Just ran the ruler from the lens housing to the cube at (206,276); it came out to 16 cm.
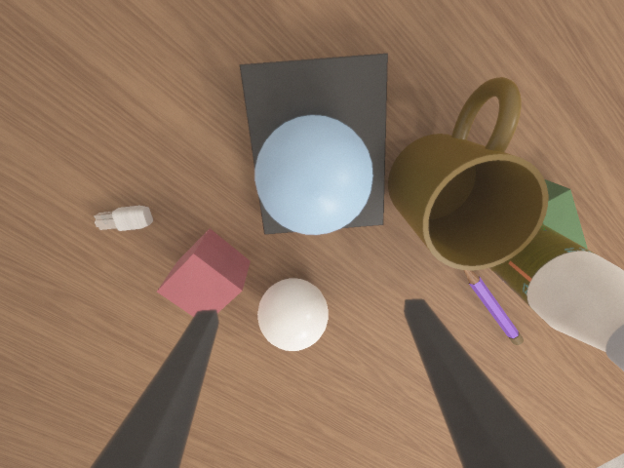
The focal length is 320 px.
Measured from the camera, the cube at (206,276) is 16 cm away.
